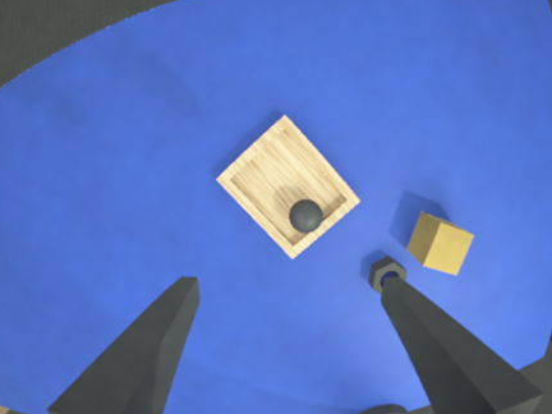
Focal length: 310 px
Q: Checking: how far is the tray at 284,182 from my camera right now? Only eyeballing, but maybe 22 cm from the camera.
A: 26.1 cm.
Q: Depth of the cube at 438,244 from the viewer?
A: 23.4 cm.
